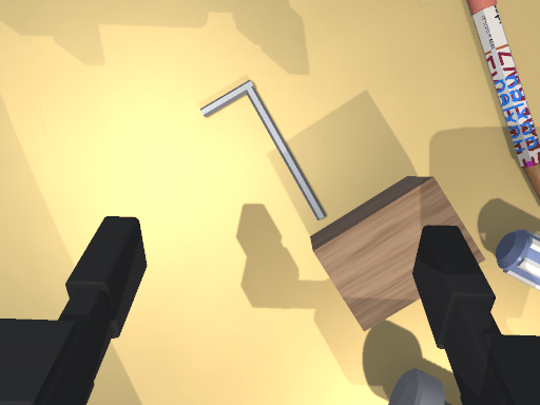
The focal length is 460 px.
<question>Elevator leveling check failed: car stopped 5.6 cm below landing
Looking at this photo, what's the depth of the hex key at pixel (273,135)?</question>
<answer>21 cm or so.</answer>
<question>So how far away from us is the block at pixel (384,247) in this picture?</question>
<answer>Somewhere near 17 cm.</answer>
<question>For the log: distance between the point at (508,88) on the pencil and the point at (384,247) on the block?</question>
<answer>About 9 cm, straight-line.</answer>
